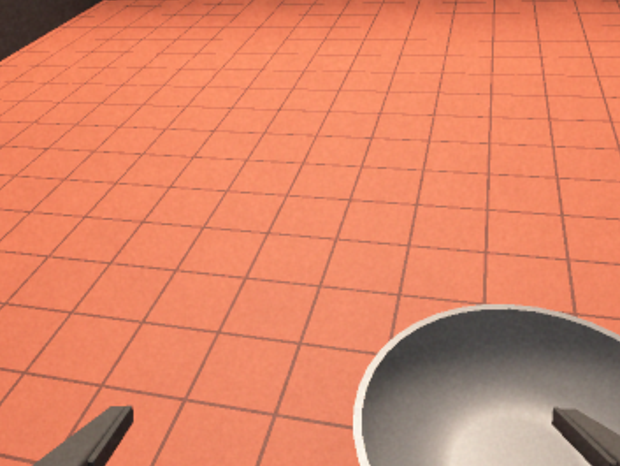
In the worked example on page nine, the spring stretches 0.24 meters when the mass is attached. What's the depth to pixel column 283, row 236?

0.359 meters

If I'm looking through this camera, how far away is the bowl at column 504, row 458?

0.225 meters

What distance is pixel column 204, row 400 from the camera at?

0.262 meters

